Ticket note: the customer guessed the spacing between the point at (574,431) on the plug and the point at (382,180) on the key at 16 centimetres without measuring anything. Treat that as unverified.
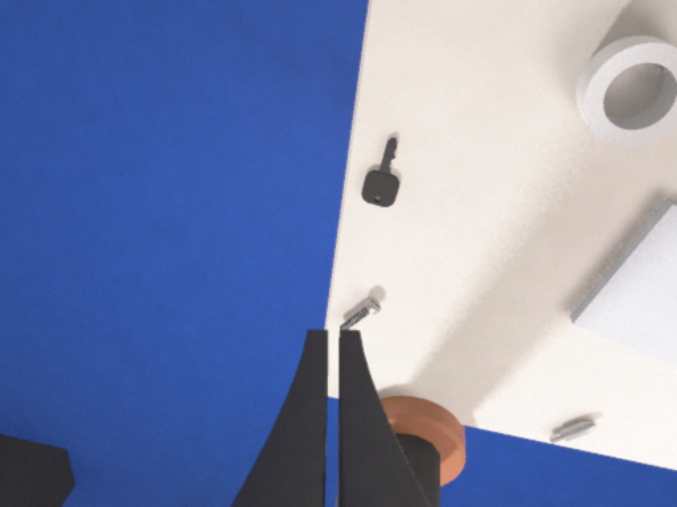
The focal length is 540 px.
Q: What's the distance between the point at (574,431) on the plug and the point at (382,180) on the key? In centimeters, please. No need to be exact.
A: around 24 centimetres
